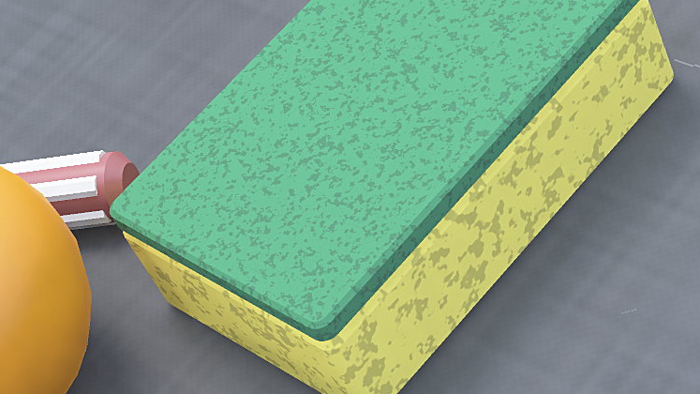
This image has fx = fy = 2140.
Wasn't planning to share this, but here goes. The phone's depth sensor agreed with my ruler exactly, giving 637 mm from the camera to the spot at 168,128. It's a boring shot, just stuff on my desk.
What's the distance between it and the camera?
637 mm.
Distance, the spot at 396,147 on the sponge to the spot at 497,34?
42 mm
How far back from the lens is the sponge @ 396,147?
It's 538 mm away.
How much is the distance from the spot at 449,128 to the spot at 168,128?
It comes to 128 mm.
